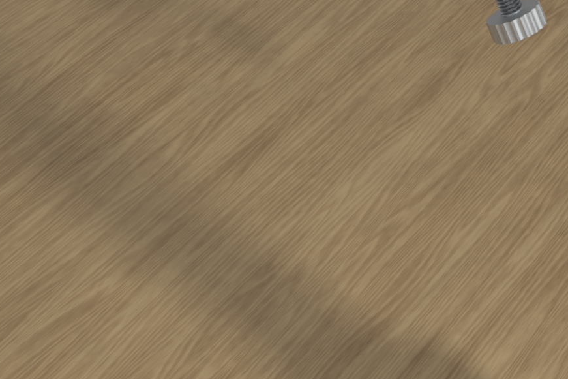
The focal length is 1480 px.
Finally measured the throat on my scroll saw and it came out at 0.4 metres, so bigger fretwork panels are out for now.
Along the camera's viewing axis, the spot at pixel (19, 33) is 1.6 metres out.
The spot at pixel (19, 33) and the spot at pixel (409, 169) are 0.5 metres apart.
